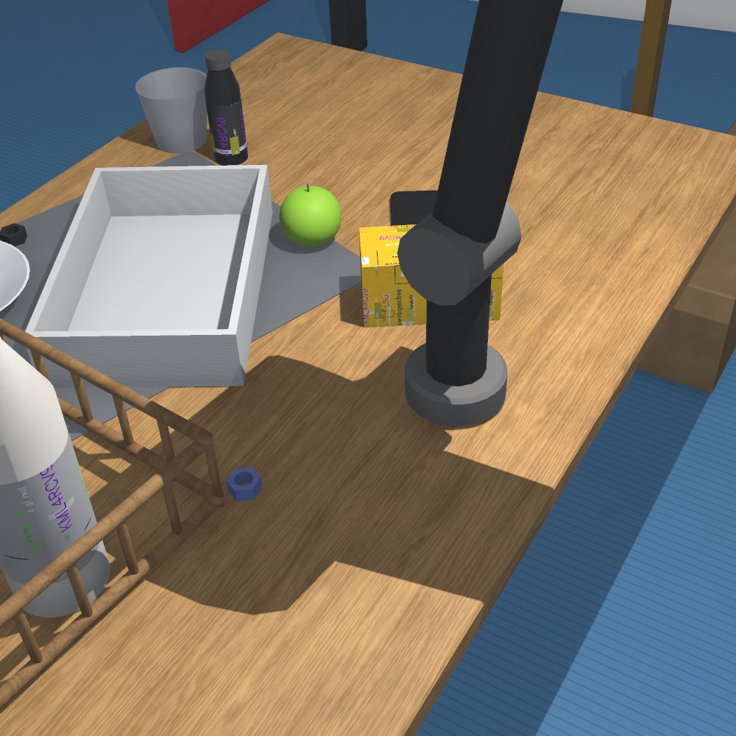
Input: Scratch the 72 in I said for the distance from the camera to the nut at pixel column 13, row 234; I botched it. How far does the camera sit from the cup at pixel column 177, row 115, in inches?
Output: 50.3 in
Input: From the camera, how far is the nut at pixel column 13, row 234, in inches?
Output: 45.9 in
